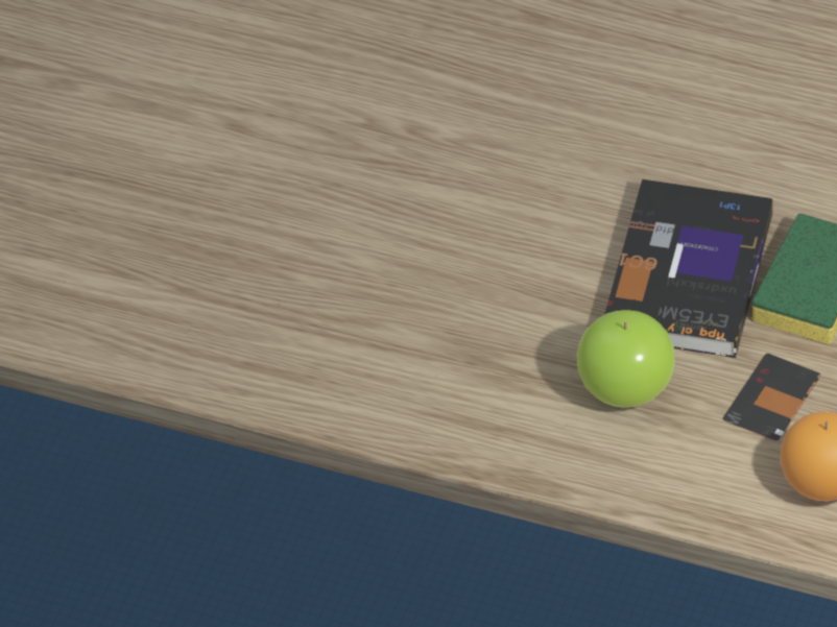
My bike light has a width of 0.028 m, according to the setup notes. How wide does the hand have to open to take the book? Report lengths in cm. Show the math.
Distance from the camera ≈ 491.1 cm
Edge pixels: (623, 248), (755, 281)
Apparent size = sqrt((755 - 623)^2 + (281 - 248)^2) = 136 px
Focal length ≈ 5620 px
Actual size = distance from the camera * apparent size / focal length = 491.1 * 136 / 5620 = 11.9 cm
